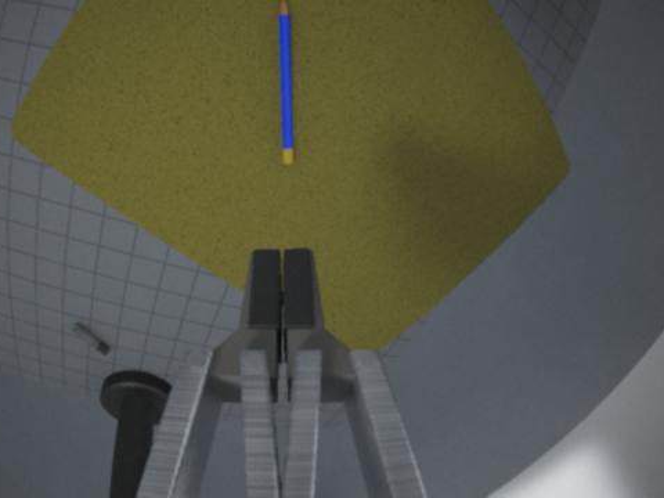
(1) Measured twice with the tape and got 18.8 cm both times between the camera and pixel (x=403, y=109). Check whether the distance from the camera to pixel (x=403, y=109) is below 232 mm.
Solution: yep
